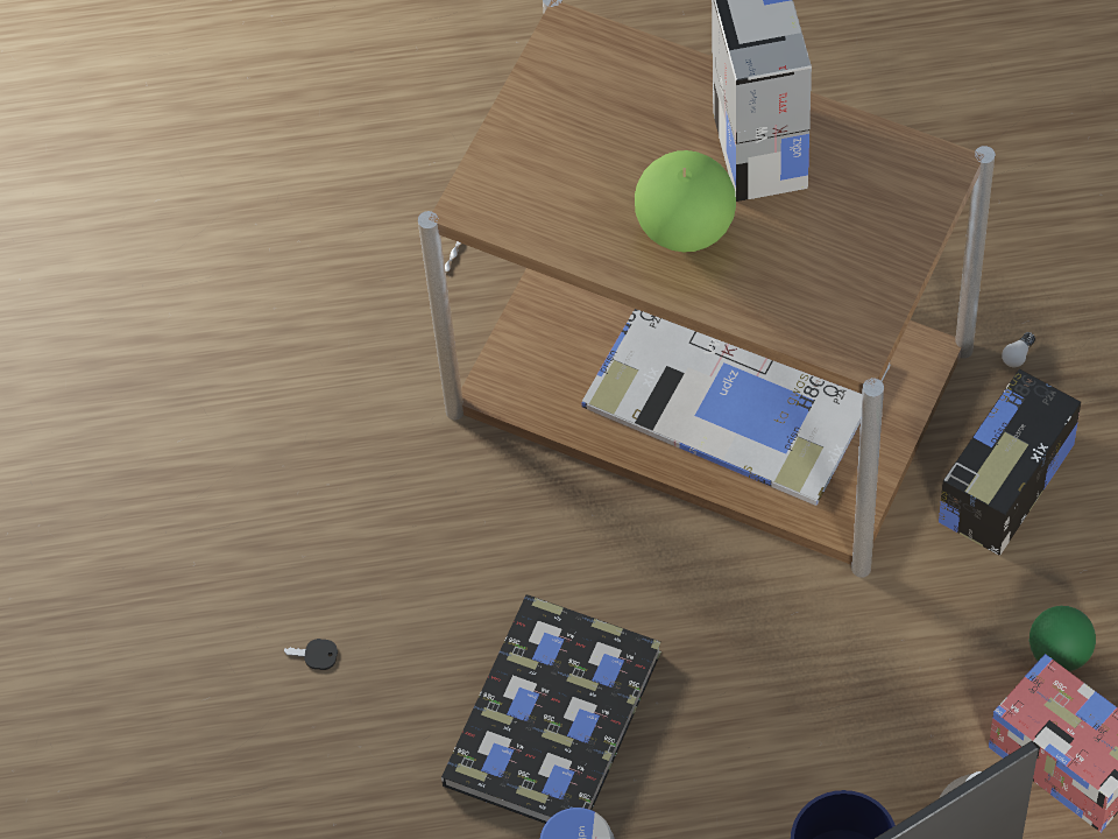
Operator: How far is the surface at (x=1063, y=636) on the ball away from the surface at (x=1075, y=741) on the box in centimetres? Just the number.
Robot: 11
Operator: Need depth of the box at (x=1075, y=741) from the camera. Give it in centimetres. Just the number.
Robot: 298
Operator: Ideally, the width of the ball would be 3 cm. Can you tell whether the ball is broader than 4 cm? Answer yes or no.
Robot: yes
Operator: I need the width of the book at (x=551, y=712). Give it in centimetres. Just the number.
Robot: 13
